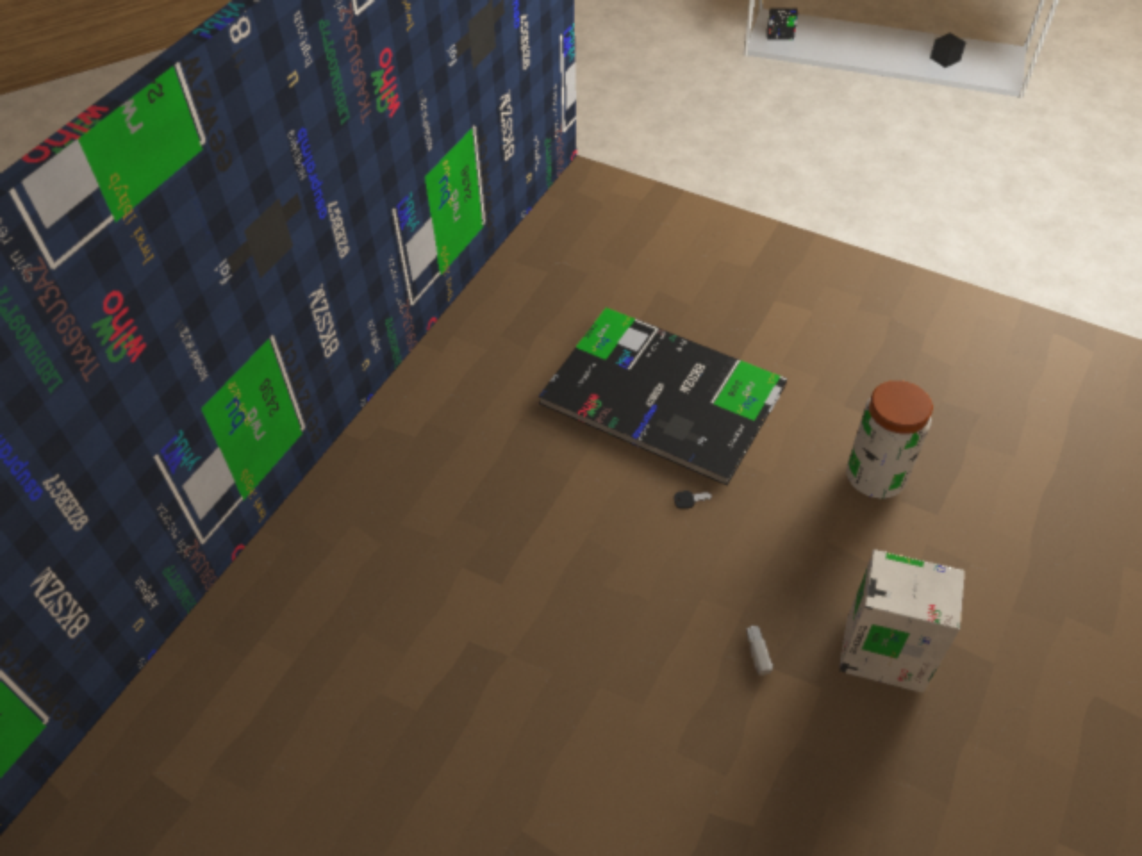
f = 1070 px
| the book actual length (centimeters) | 23.9 |
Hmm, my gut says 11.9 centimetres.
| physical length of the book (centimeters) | 23.9 |
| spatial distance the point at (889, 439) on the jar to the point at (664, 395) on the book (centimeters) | 26.9 |
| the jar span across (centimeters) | 6.3 |
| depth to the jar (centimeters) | 106.8 |
